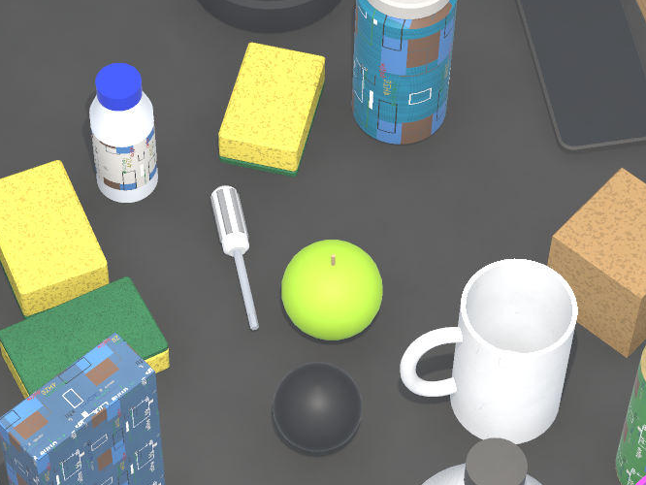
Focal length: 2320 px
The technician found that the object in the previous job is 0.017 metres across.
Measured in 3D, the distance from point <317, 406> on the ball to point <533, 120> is 0.3 metres.
